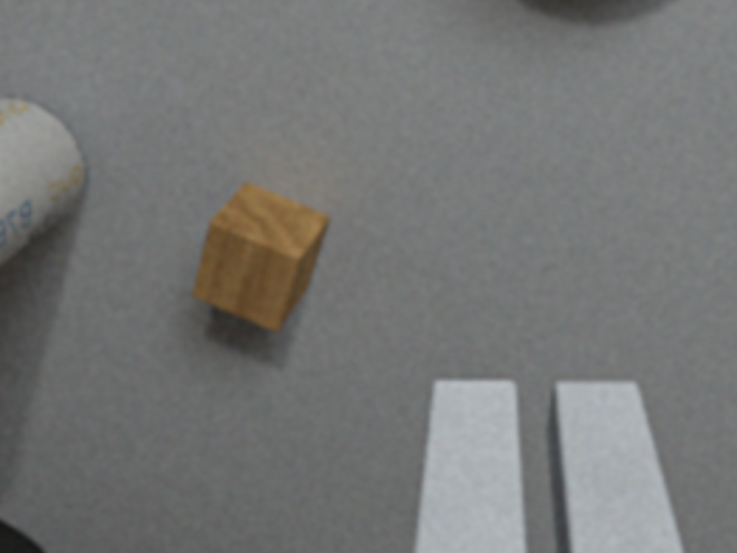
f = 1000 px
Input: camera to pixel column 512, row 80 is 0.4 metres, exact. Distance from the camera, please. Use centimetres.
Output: 40 centimetres
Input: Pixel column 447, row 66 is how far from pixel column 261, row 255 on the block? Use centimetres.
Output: 11.1 centimetres
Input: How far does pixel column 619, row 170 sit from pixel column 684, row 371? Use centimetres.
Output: 10.1 centimetres
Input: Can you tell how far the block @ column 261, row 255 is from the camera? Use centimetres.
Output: 42.6 centimetres
